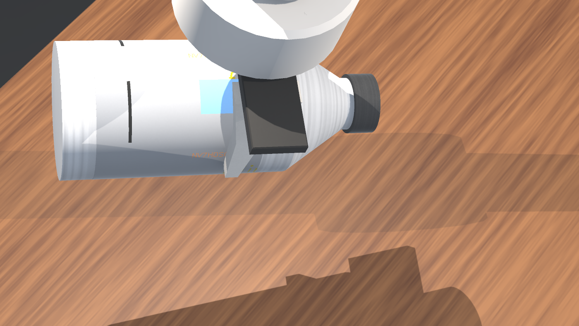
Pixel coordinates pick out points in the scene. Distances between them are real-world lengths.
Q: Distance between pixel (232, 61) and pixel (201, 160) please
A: 93mm
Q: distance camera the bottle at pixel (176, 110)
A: 501mm
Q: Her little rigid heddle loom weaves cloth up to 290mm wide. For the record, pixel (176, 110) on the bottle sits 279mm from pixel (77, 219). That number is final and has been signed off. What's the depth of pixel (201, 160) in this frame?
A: 518mm
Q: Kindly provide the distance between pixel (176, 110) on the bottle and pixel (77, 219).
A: 279mm
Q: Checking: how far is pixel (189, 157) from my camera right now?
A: 514mm
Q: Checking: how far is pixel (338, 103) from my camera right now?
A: 540mm
